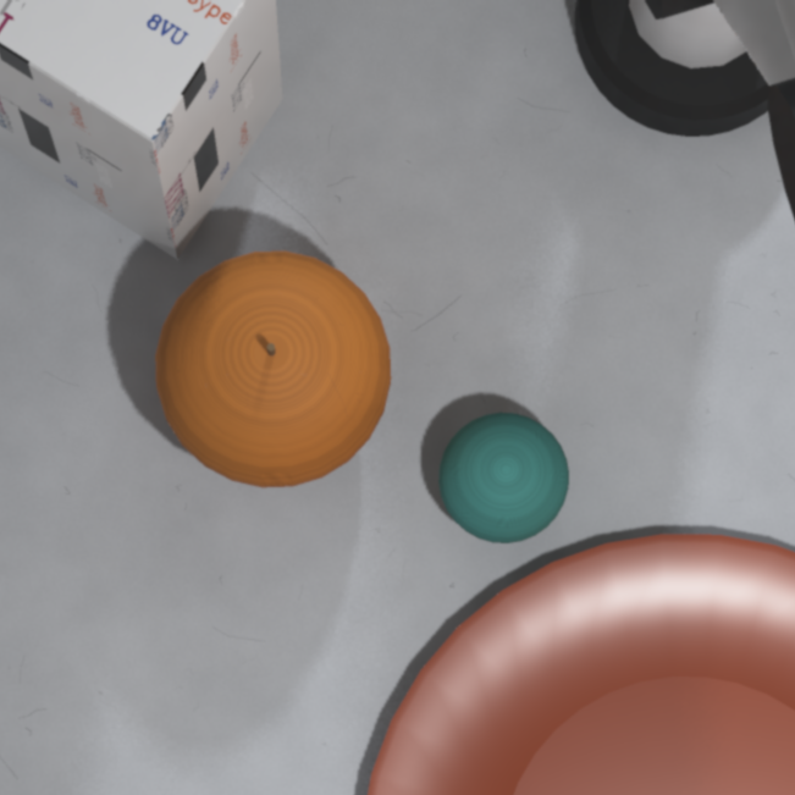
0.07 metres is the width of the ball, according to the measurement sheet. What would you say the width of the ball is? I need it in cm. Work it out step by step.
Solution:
Physical size = 7.0 cm (given)
So the width is 7.0 cm.
